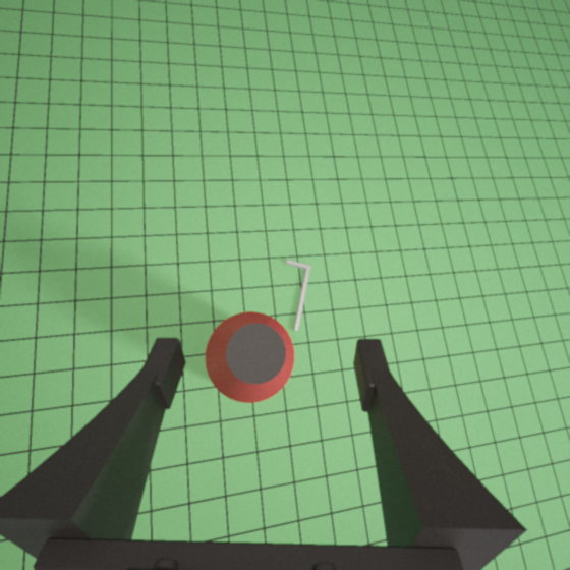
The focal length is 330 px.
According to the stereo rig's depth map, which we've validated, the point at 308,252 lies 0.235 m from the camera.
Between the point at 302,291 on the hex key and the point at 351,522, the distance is 0.144 m.
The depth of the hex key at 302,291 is 0.224 m.
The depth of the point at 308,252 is 0.235 m.
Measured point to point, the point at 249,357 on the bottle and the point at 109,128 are 0.209 m apart.
